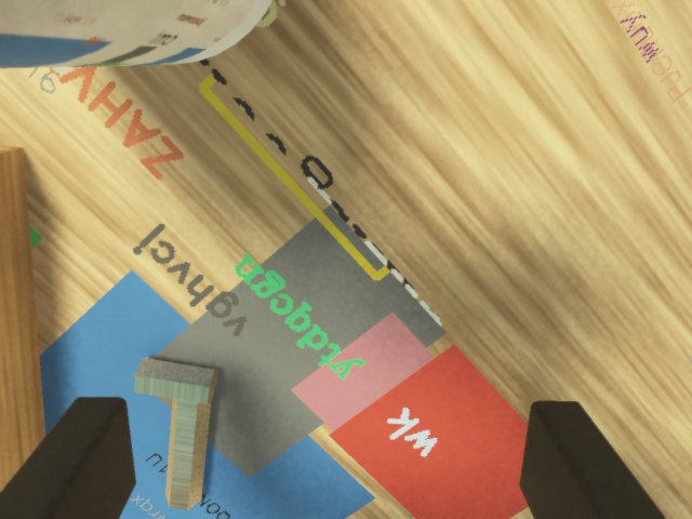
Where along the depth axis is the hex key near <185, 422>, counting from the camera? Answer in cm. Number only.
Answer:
14
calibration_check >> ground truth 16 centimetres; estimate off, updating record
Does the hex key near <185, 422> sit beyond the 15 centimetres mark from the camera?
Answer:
Yes.
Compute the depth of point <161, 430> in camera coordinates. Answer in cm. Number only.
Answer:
17
